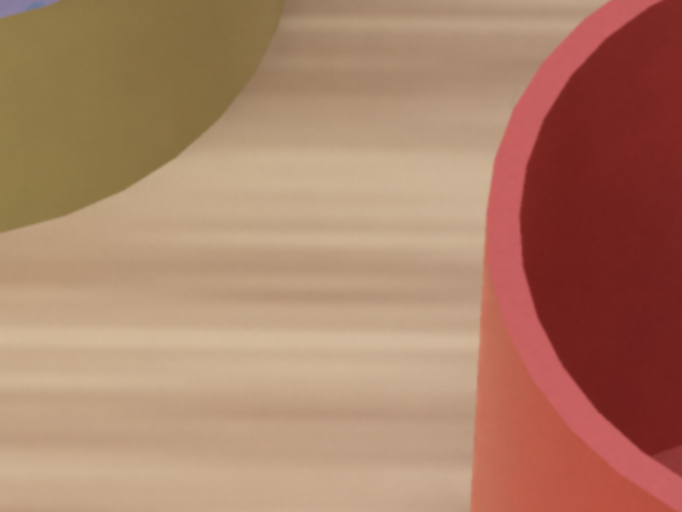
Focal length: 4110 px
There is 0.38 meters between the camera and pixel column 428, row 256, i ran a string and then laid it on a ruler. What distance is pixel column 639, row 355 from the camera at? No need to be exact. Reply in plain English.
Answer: That's 0.35 meters.
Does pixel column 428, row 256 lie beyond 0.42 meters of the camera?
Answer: Nope.
